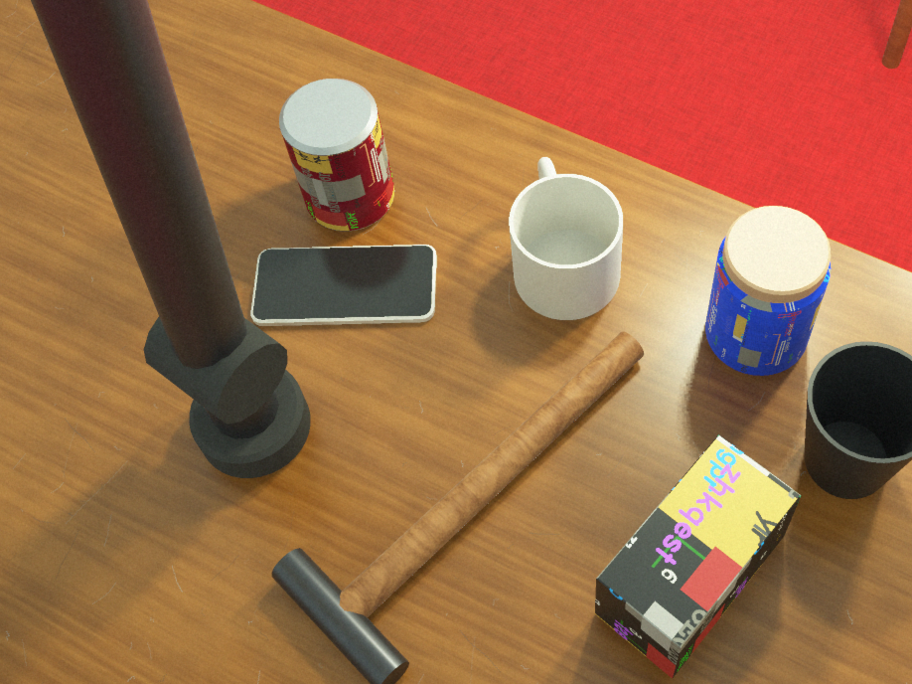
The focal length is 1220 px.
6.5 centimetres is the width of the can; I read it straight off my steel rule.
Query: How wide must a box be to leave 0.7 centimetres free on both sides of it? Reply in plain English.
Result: It works out to 7.9 centimetres.
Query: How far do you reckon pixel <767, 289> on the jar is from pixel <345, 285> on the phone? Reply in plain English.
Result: As the crow flies, pixel <767, 289> on the jar to pixel <345, 285> on the phone is 31 centimetres.
